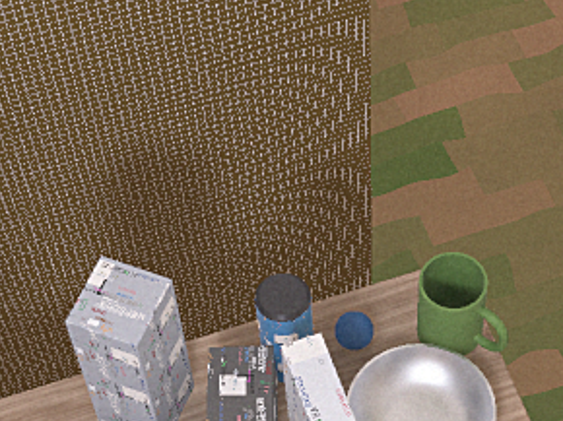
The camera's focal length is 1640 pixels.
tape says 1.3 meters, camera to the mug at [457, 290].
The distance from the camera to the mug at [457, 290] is 1.3 meters.
